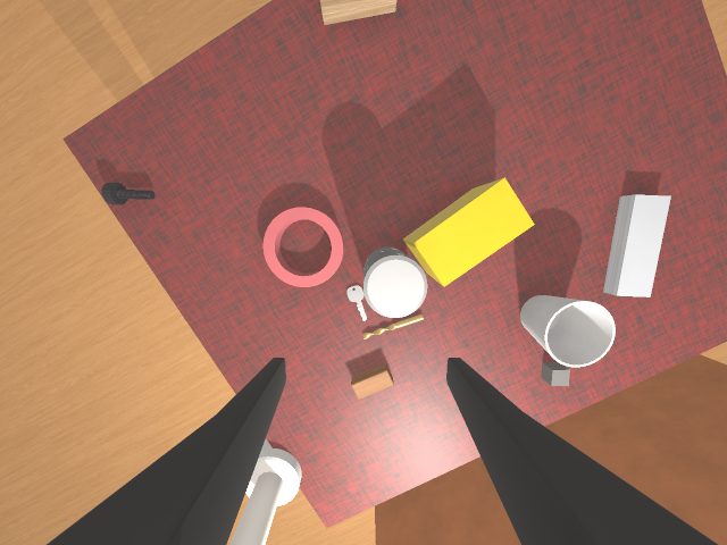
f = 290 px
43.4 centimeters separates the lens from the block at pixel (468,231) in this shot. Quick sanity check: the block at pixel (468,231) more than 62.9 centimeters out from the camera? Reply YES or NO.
NO.
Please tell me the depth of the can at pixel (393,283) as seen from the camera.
Seen from the camera, the can at pixel (393,283) lies at a depth of 40.8 centimeters.
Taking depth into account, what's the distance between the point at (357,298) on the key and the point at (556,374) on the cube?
The direct distance between the point at (357,298) on the key and the point at (556,374) on the cube works out to 41.8 centimeters.
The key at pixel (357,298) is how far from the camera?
The key at pixel (357,298) sits 58.2 centimeters from the camera.
